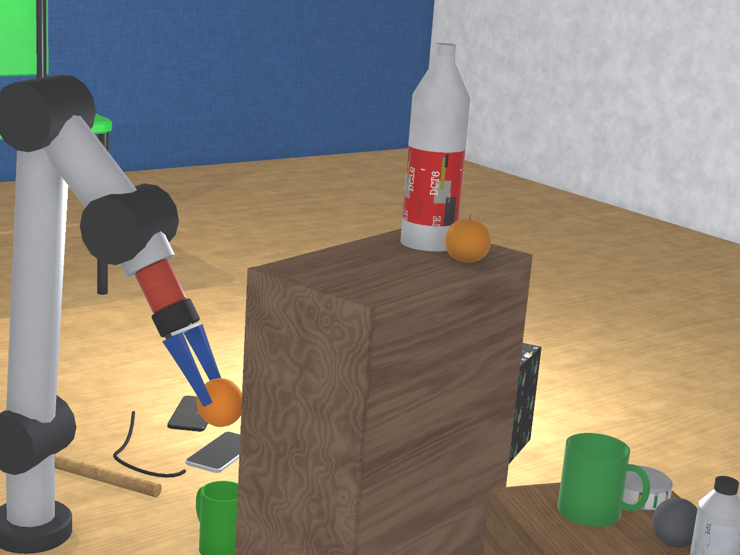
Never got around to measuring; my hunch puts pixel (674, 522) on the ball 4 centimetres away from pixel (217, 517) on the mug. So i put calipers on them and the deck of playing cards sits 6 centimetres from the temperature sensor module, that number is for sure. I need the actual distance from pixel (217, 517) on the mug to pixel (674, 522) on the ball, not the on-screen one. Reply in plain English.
Straight-line distance, pixel (217, 517) on the mug to pixel (674, 522) on the ball: 73 centimetres.

